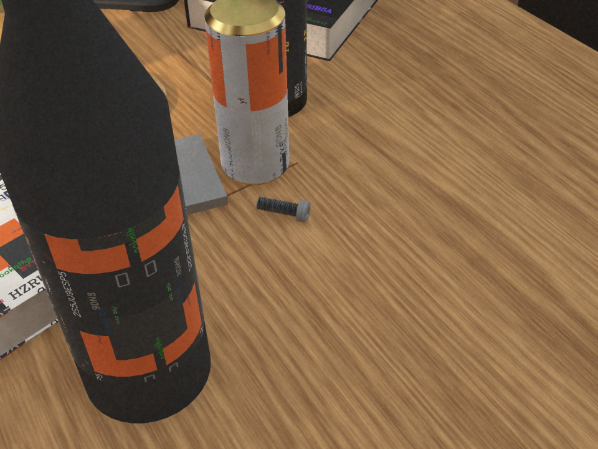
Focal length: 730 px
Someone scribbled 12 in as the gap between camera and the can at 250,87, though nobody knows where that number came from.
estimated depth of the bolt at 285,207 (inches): 20.7
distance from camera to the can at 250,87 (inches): 19.3
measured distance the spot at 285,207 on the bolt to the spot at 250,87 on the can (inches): 3.6
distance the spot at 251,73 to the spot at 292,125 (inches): 5.3
